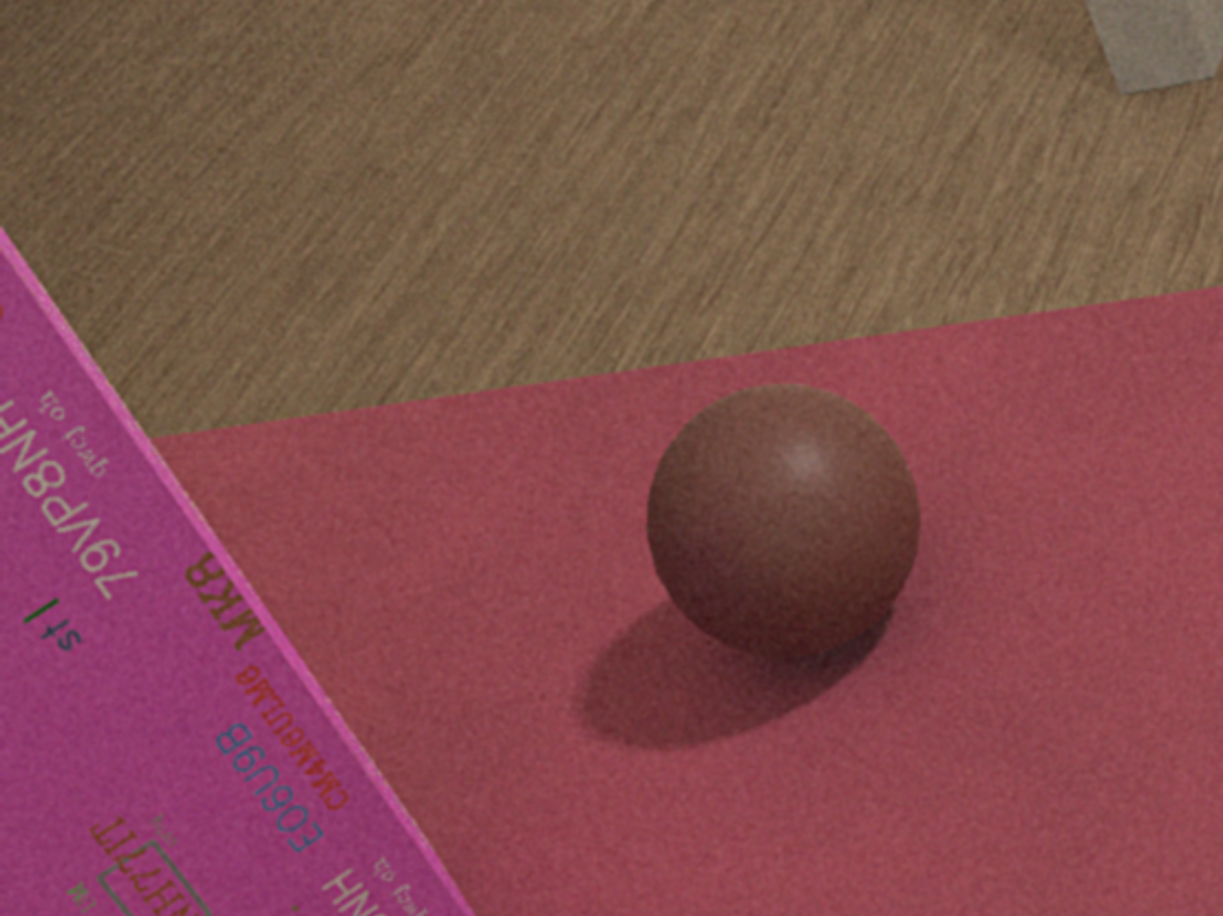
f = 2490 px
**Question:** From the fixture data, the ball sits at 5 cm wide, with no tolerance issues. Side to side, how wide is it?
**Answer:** 5 cm.

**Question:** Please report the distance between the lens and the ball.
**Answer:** 44 cm.

